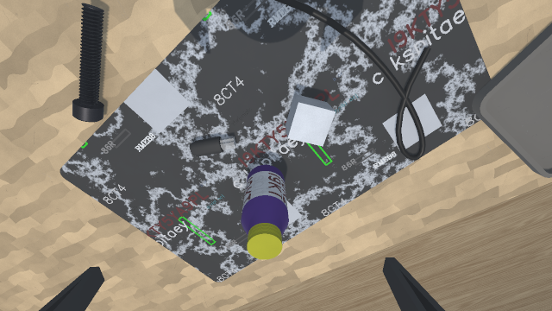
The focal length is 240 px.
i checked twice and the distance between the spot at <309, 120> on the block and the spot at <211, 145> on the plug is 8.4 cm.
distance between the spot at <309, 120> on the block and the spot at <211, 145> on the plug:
8.4 cm
